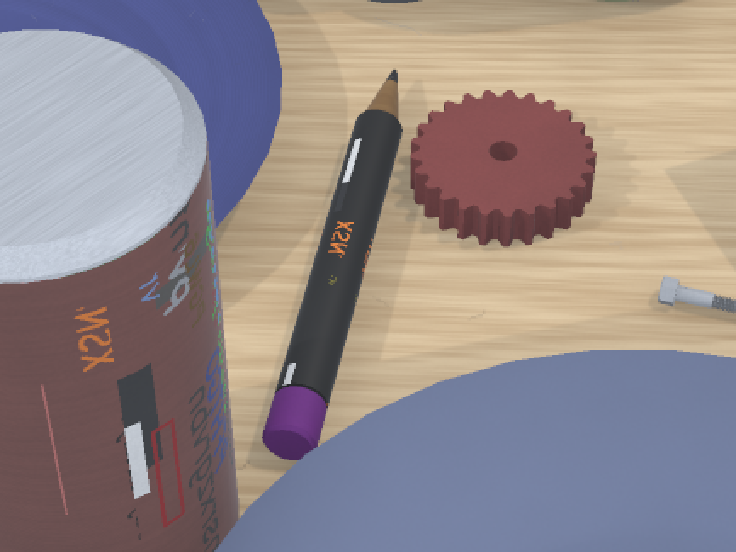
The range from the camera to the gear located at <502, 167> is 516 mm.
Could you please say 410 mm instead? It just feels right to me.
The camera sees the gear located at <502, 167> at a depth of 516 mm.
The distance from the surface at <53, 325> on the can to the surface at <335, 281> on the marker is 143 mm.
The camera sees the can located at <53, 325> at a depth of 352 mm.
